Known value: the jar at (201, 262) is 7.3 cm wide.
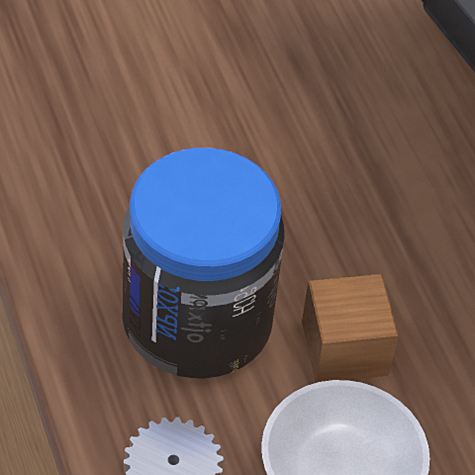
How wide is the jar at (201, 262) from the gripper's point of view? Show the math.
Real span = 7.3 cm (from the question)
There's nothing to calculate: the width is 7.3 cm.
